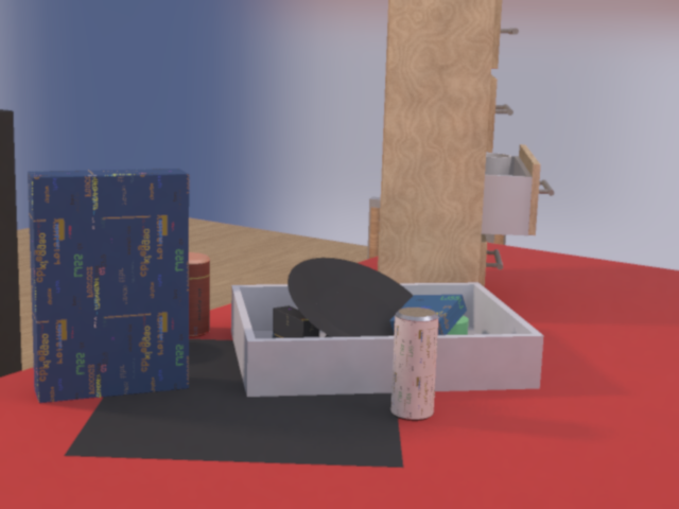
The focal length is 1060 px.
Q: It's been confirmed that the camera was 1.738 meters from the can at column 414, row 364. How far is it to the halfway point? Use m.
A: 0.869 meters
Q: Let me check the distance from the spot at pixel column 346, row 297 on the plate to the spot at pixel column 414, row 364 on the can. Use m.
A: Roughly 0.379 meters
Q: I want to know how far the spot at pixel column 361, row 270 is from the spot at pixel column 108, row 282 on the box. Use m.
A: Roughly 0.576 meters
